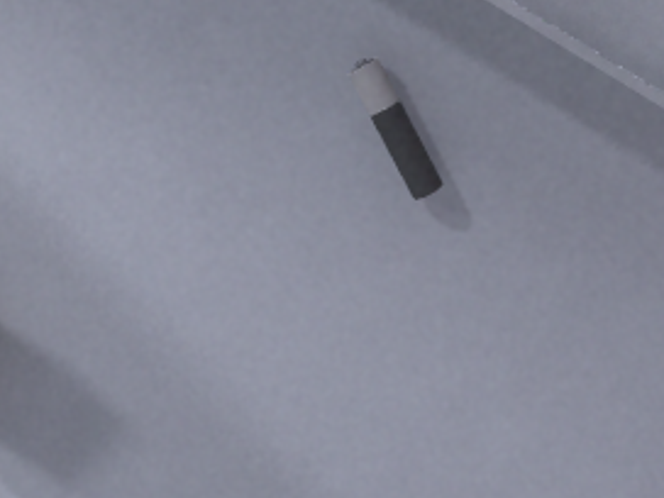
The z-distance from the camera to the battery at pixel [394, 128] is 15.3 inches.
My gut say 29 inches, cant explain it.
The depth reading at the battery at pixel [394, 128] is 15.3 inches.
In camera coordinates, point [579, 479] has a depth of 16.7 inches.
